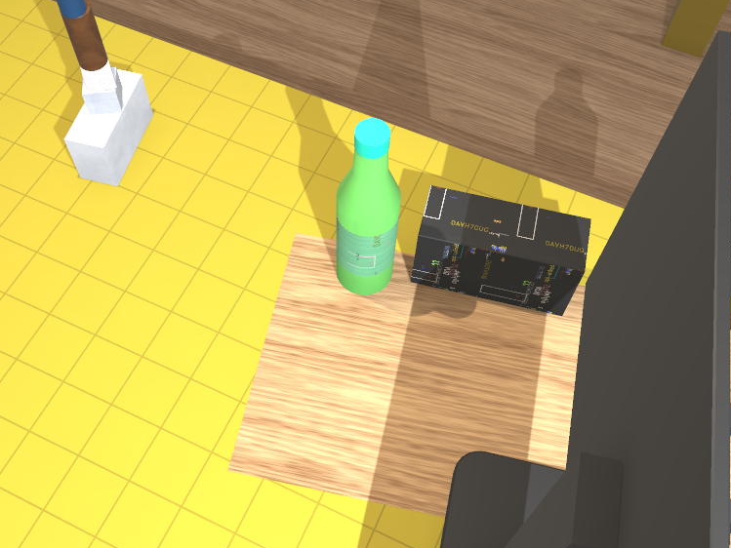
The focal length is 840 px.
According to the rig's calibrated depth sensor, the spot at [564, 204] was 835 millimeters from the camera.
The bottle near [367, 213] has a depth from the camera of 665 millimeters.
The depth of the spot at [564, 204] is 835 millimeters.
